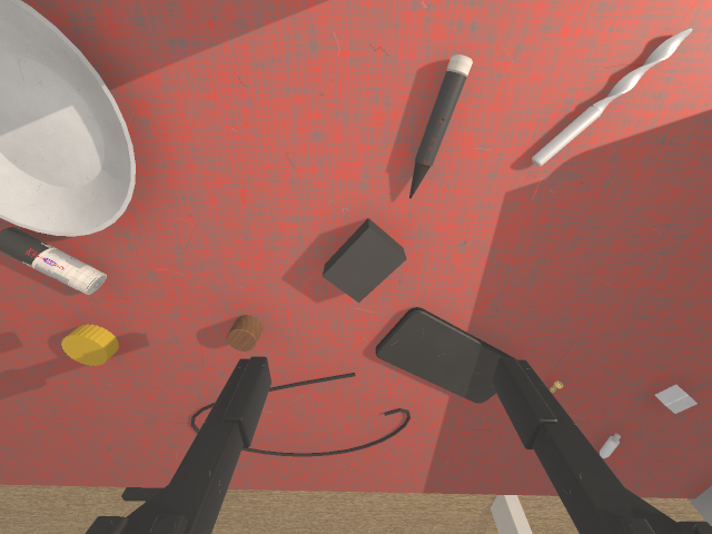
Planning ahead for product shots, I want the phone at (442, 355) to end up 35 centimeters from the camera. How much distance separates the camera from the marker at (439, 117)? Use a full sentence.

In camera coordinates, the marker at (439, 117) has a depth of 17.9 centimeters.

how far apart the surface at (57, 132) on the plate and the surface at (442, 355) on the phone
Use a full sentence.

Measured point to point, the surface at (57, 132) on the plate and the surface at (442, 355) on the phone are 35.4 centimeters apart.

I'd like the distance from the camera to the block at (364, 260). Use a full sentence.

Relative to the camera, the block at (364, 260) sits at a depth of 22 centimeters.

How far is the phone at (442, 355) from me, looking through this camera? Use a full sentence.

The z-distance from the camera to the phone at (442, 355) is 28.6 centimeters.

